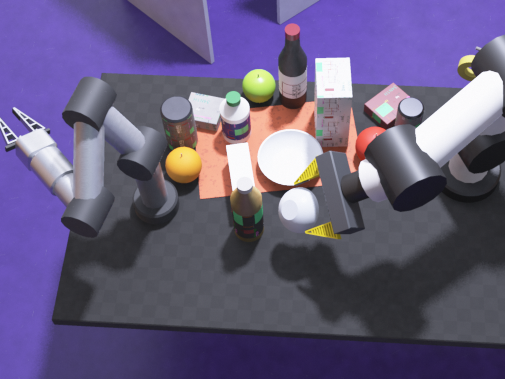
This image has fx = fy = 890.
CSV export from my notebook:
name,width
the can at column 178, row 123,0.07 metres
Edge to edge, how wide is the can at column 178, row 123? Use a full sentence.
Width-wise, the can at column 178, row 123 comes in at 0.07 metres.

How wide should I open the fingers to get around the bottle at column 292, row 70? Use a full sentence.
Width-wise, the bottle at column 292, row 70 comes in at 0.06 metres.

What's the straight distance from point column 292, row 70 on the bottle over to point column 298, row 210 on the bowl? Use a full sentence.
As the crow flies, point column 292, row 70 on the bottle to point column 298, row 210 on the bowl is 0.36 metres.

